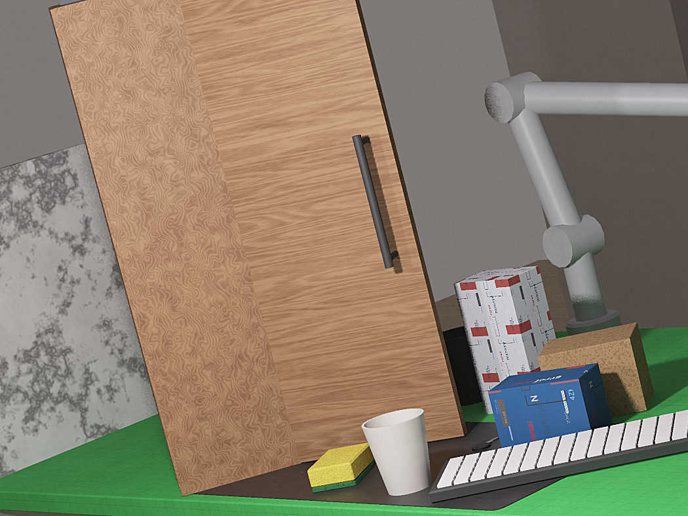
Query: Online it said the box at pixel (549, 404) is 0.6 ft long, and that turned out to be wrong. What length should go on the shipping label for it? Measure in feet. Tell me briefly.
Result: I'd put the box at pixel (549, 404) at 0.4 ft.
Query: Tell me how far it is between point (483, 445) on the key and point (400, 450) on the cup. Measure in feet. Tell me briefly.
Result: Just about 0.6 ft.
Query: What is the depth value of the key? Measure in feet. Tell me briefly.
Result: Close to 9.2 ft.
